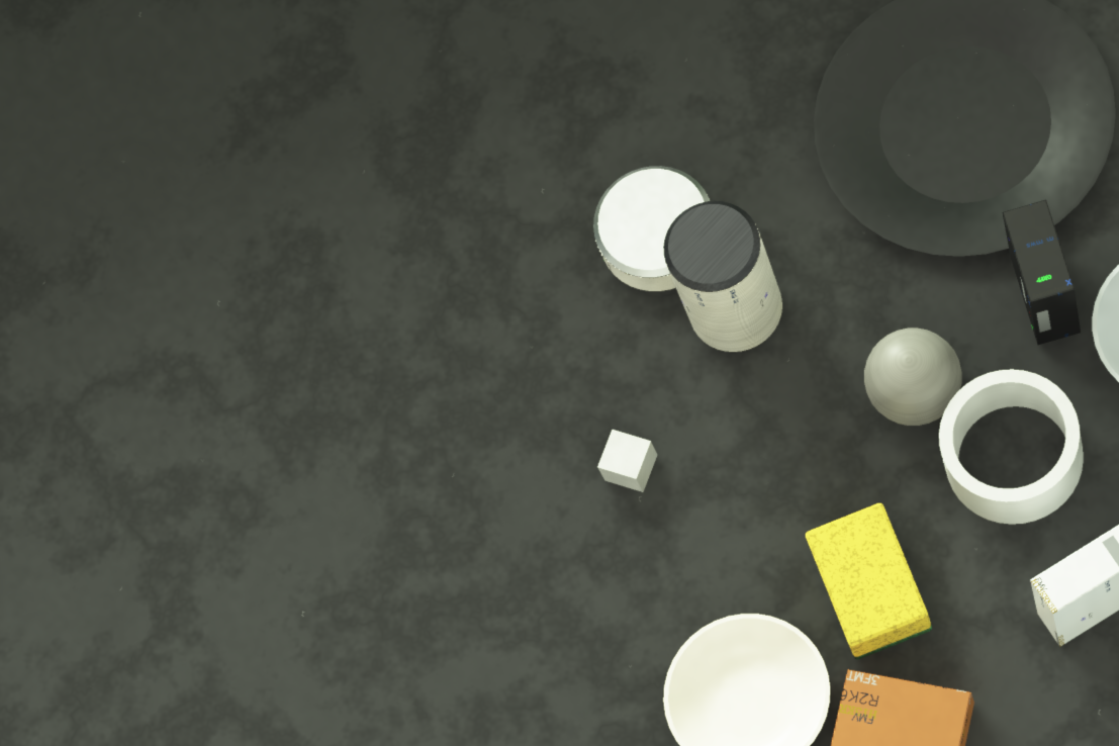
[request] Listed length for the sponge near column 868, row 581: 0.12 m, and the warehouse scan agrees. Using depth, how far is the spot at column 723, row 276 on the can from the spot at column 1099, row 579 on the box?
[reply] It comes to 0.42 m.
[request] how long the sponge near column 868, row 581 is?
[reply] The stated value is 0.12 m.
